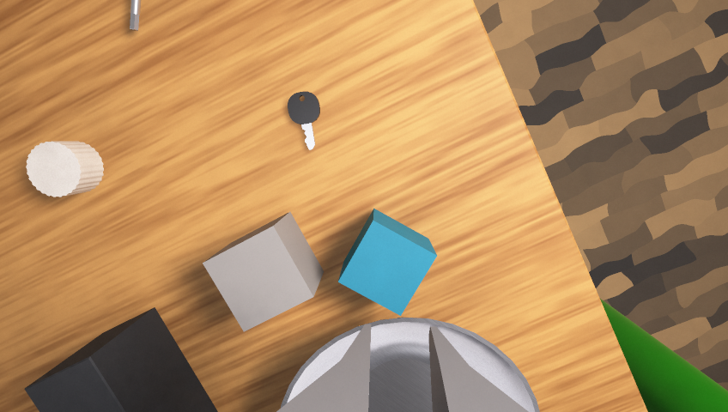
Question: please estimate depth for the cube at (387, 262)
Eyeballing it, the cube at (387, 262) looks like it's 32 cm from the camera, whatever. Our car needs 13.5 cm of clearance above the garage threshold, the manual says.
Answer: 26.8 cm.

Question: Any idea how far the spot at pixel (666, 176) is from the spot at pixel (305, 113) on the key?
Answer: 116.9 cm.

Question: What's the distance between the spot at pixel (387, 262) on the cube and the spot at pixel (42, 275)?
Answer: 26.8 cm.

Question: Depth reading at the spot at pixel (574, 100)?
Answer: 109.4 cm.

